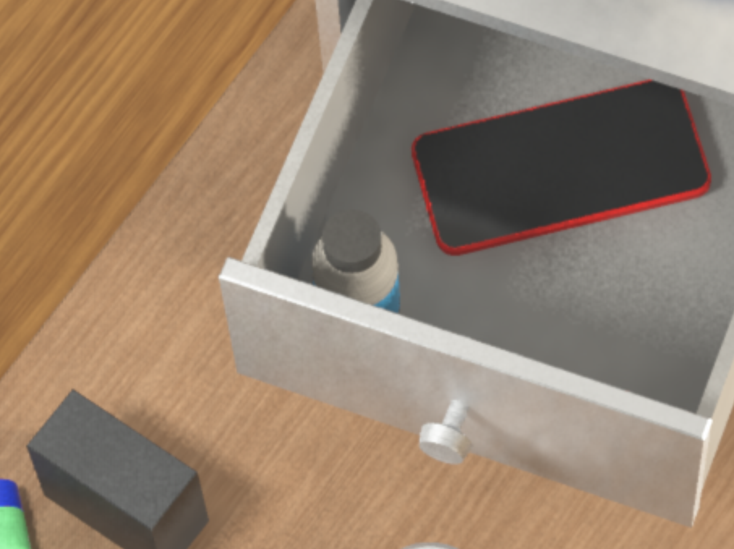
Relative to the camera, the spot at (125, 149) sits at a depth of 2.88 m.
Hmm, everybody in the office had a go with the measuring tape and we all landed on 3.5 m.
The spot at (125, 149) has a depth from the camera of 3.5 m.
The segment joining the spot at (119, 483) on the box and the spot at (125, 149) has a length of 1.3 m.
